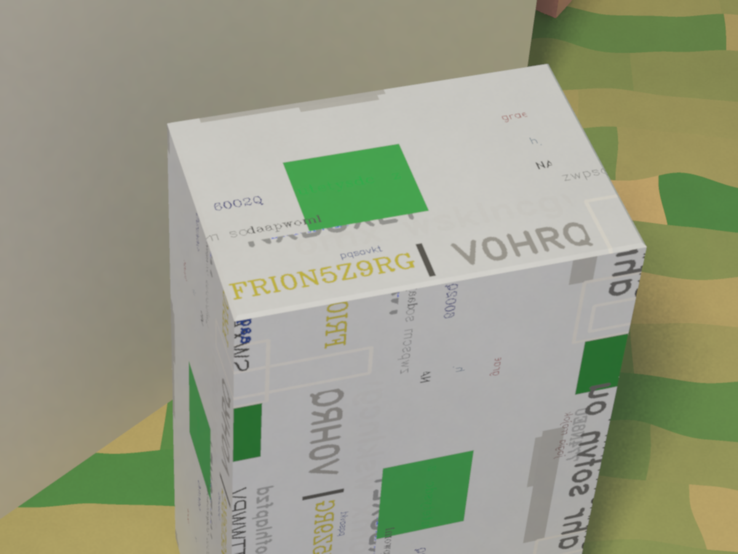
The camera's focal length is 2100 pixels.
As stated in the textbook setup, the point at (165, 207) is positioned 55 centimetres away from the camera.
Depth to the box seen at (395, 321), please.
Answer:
43.8 centimetres.
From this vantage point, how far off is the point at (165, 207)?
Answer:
55 centimetres.
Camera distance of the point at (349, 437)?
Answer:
46.2 centimetres.
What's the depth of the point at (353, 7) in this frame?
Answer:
56.4 centimetres.
